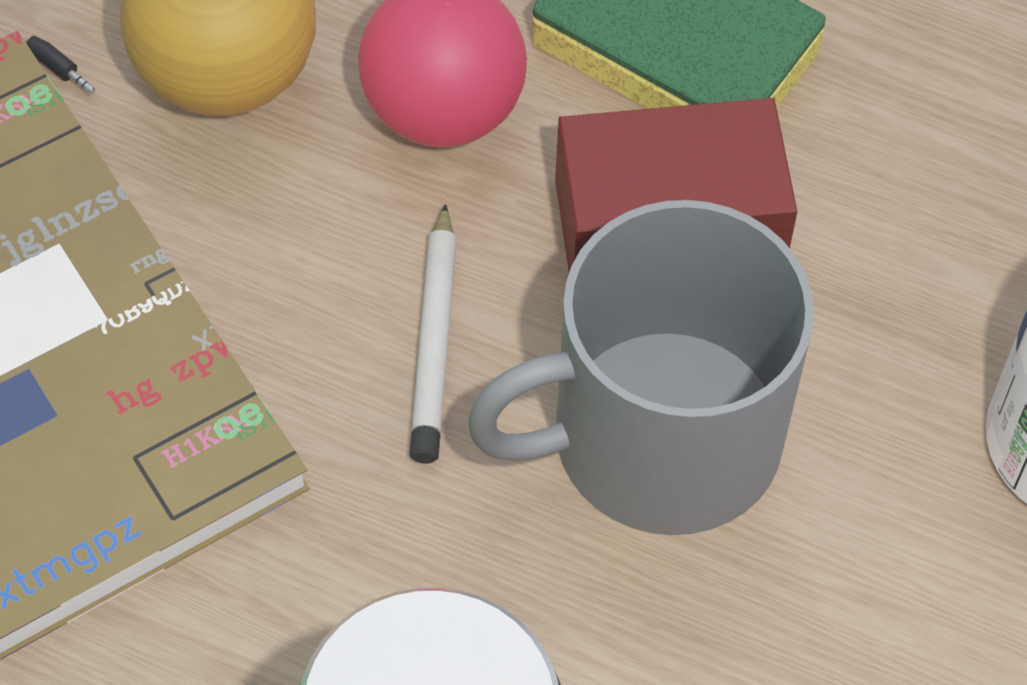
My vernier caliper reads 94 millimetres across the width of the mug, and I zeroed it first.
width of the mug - 94 millimetres
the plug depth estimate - 1021 millimetres
